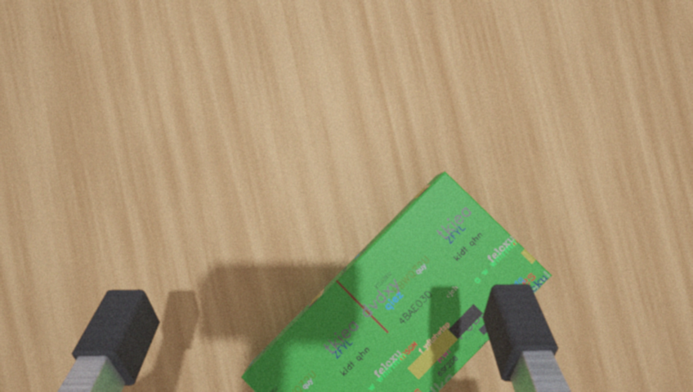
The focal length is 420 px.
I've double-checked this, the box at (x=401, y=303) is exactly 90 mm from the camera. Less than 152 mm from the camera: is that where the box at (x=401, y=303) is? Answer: yes
